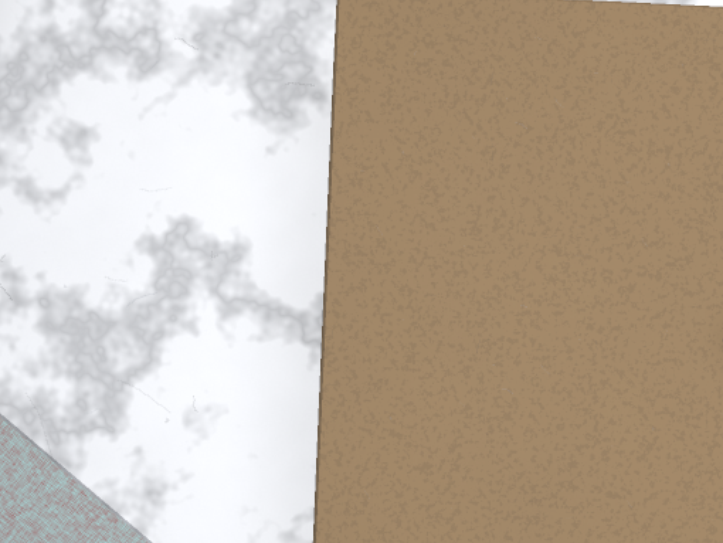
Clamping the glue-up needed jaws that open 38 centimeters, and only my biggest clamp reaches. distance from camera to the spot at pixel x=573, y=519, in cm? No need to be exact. approx. 24 centimeters
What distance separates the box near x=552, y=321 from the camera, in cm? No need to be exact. approx. 23 centimeters
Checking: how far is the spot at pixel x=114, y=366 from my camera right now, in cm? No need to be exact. approx. 31 centimeters
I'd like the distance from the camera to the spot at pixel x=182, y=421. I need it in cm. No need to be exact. approx. 31 centimeters
